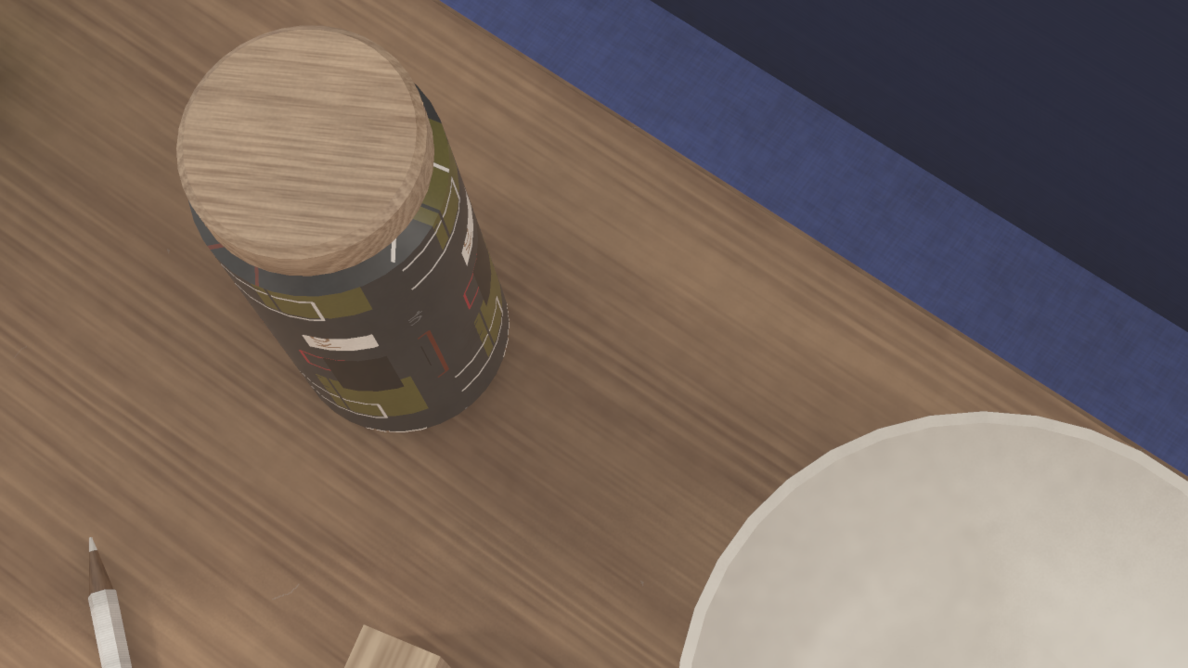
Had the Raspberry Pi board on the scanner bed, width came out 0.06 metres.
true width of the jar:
0.06 metres
